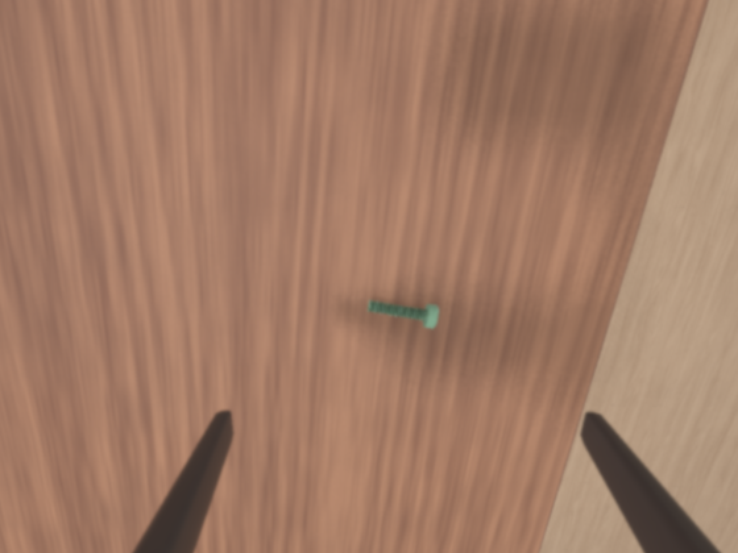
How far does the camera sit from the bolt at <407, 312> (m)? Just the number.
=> 0.157
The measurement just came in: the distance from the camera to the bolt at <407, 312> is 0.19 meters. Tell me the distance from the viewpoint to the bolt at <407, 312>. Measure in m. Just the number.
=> 0.19
